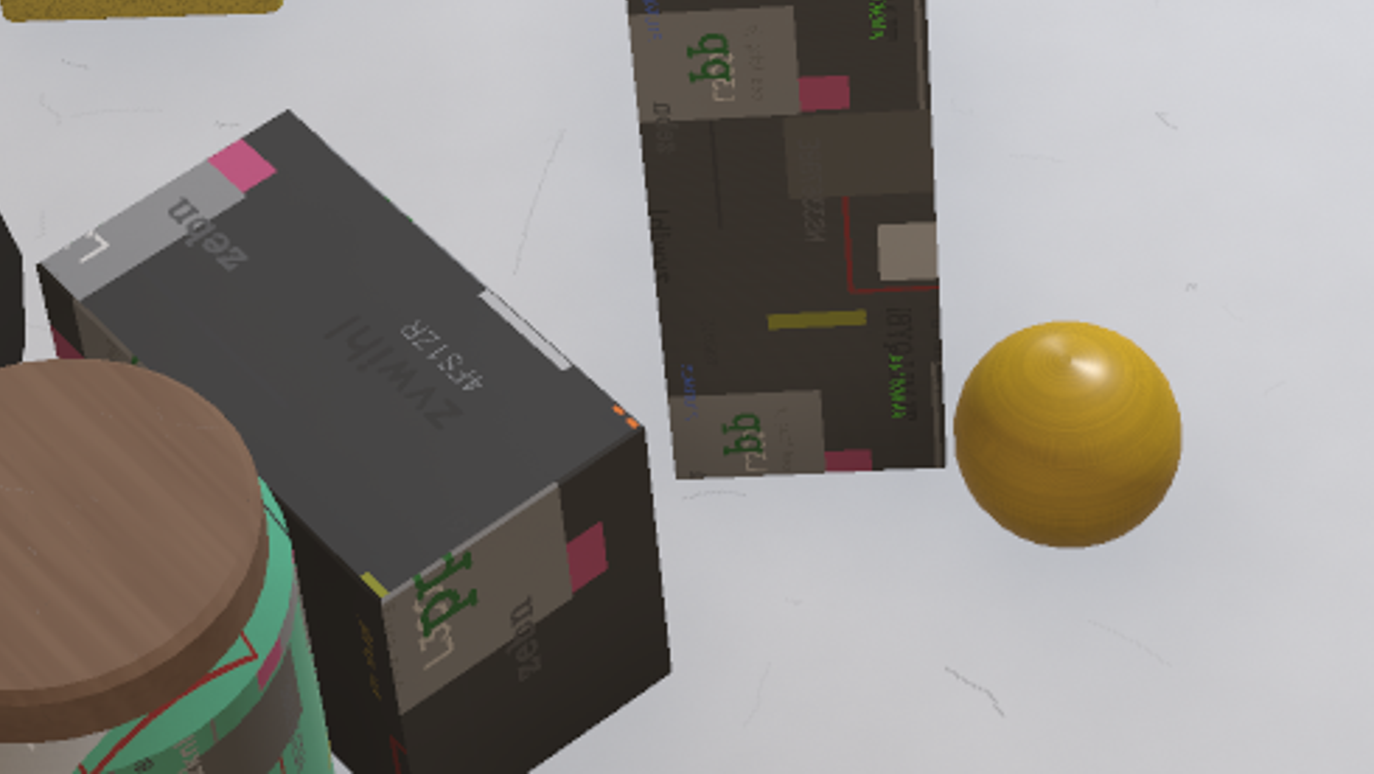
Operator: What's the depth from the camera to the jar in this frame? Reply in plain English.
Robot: The depth is 866 millimeters.
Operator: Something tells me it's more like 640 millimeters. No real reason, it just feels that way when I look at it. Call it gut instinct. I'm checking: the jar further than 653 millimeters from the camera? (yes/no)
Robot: Yes.
